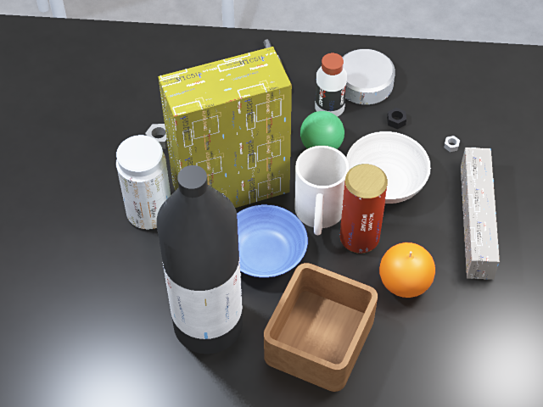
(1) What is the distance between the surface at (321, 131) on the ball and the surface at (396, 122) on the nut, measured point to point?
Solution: 12.7 cm
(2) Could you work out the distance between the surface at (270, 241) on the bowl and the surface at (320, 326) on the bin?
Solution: 14.3 cm
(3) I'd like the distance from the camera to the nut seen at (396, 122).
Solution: 150.4 cm
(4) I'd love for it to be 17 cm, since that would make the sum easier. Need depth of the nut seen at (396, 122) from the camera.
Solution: 150.4 cm
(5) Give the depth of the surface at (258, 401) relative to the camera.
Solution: 127.4 cm
